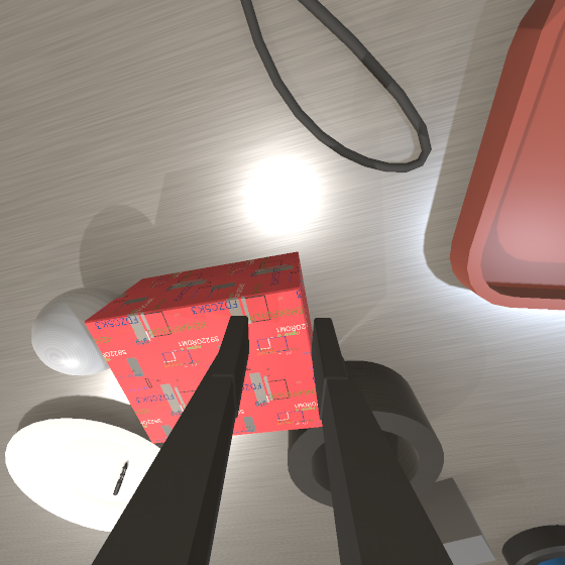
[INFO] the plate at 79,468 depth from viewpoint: 27.6 cm.
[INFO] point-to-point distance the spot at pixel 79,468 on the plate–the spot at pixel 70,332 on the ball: 22.8 cm.
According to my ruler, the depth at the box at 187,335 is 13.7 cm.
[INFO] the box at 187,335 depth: 13.7 cm.
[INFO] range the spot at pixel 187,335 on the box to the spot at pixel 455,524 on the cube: 29.2 cm.
